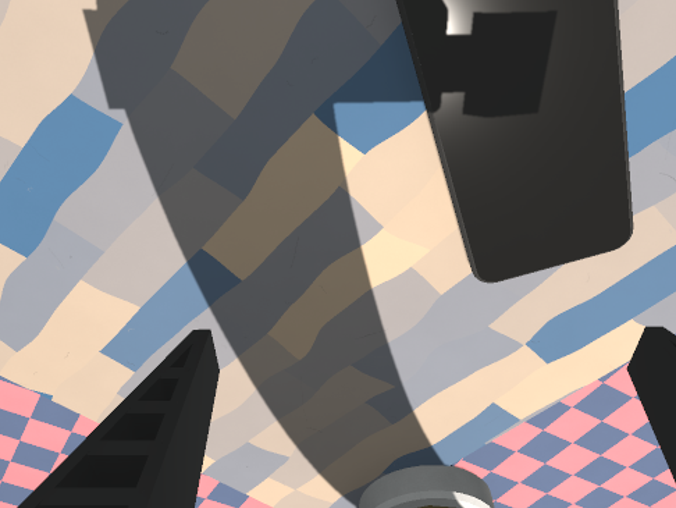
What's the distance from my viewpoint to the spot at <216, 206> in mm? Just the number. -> 236
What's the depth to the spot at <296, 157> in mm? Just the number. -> 223
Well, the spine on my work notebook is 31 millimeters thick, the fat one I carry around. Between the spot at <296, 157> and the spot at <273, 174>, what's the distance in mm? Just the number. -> 13
